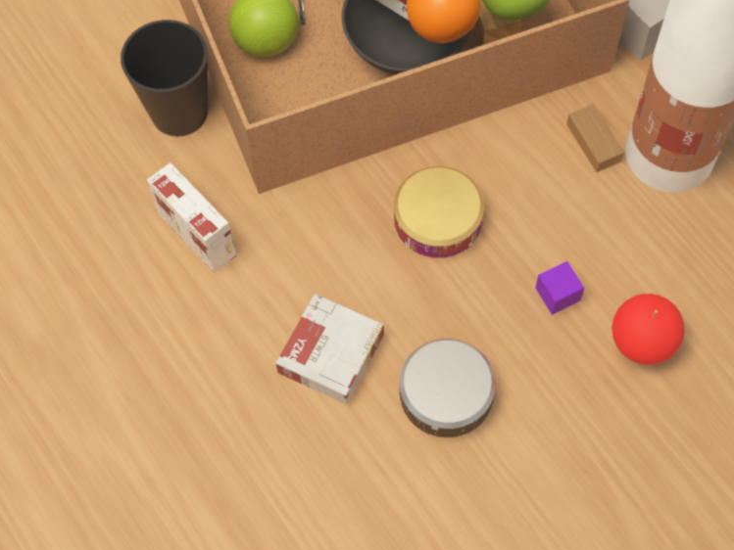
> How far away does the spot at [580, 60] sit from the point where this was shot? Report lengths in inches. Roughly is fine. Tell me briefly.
Measured from the camera, the spot at [580, 60] is 51 inches away.
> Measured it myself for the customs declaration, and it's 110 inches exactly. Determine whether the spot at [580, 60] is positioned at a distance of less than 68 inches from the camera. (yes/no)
no
